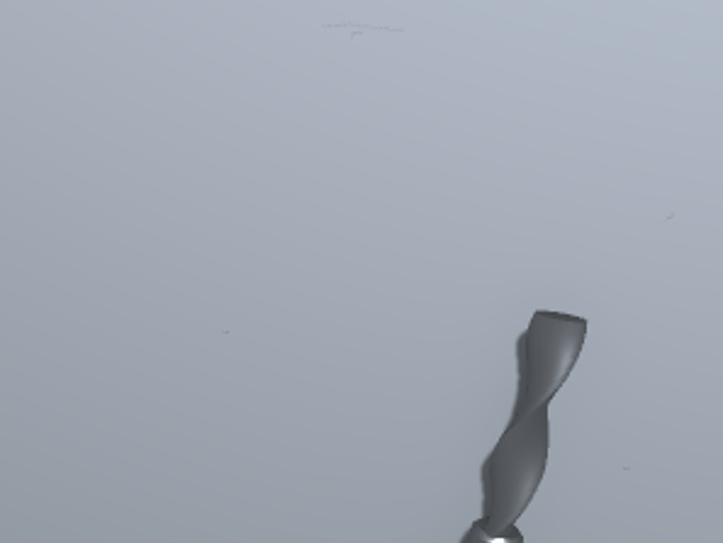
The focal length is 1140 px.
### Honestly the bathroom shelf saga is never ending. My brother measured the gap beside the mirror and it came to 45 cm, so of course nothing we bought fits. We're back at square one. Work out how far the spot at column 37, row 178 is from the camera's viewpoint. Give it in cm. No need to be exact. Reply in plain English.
Its depth is about 22 cm.

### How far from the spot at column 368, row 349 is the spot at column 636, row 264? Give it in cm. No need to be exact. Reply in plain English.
Around 6 cm.

